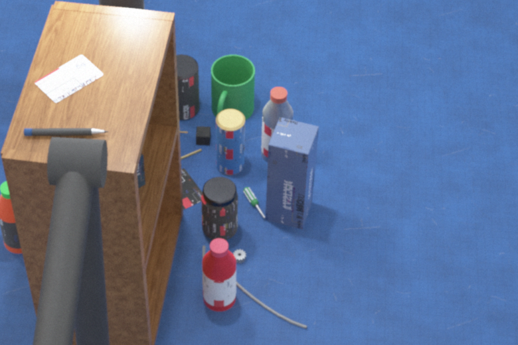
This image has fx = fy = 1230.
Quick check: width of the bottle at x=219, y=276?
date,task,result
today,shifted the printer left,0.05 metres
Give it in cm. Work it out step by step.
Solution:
Distance from the camera ≈ 205.8 cm
Edges: (202, 275), (236, 275)
Span in the image = 236 - 202 = 34 px
Real span = distance from the camera * span in the image / focal length = 205.8 * 34 / 1230 = 5.7 cm
